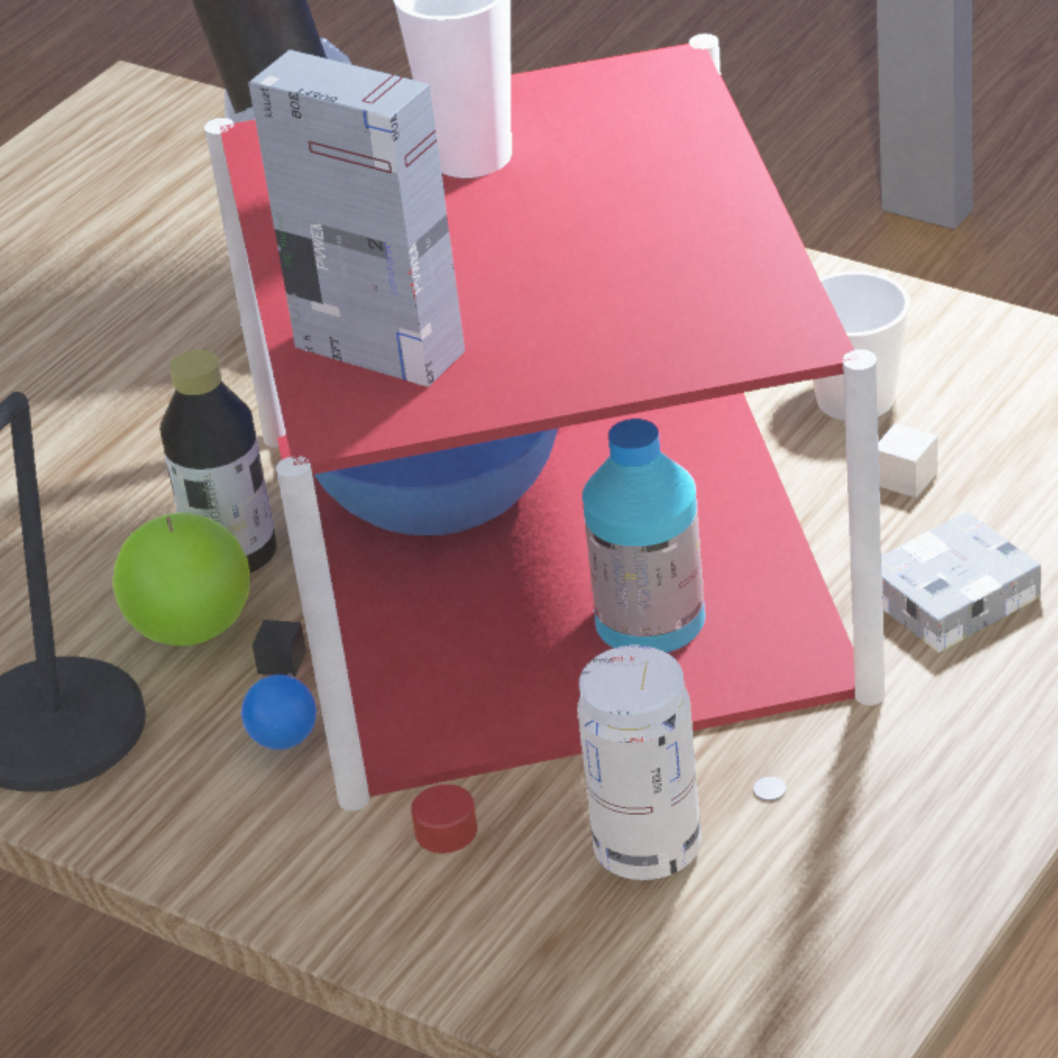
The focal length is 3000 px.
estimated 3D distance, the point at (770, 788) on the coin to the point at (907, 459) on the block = 0.29 metres
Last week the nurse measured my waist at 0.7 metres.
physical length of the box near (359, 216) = 0.18 metres
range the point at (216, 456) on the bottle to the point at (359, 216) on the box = 0.31 metres
